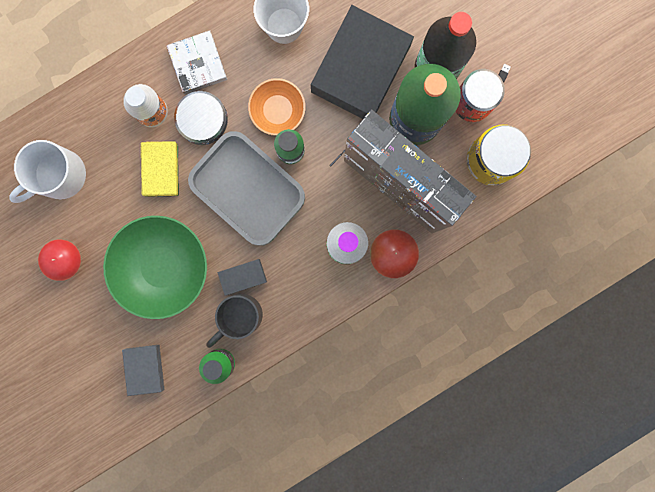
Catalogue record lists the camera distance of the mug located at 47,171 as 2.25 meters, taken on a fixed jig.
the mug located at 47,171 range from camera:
2.25 meters
